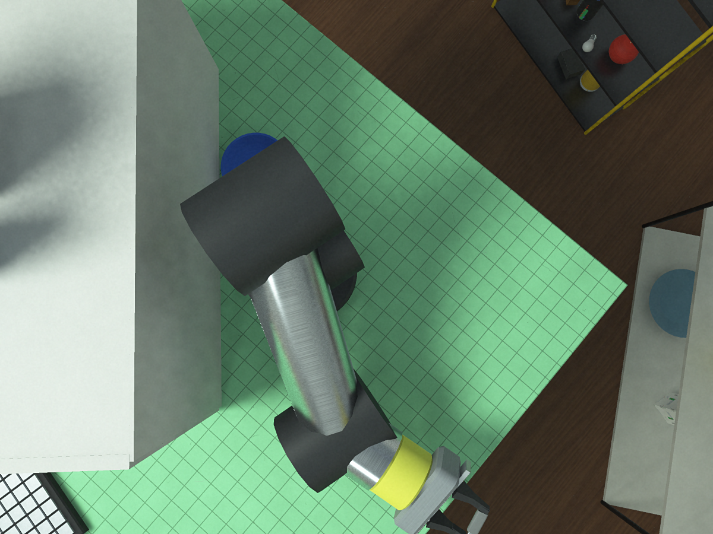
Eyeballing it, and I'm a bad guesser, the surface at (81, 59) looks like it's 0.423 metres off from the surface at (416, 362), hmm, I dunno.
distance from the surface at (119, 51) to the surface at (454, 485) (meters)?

0.557

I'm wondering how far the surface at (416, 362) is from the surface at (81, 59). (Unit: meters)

0.529

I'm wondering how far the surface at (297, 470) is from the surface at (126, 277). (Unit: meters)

0.287

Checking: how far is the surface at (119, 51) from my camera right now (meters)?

0.478

